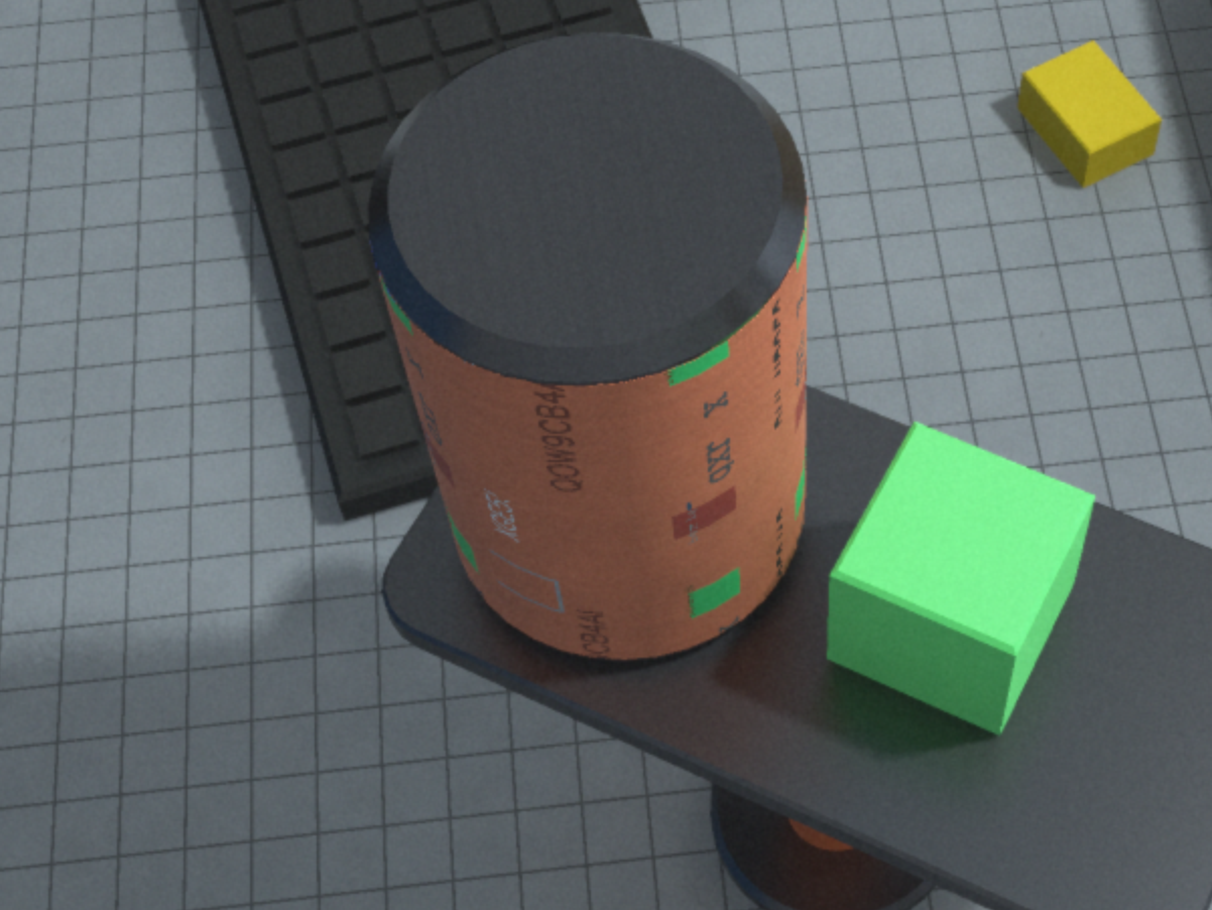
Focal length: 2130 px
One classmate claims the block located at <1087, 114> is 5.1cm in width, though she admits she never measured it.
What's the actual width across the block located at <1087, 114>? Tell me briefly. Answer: Around 4cm across.
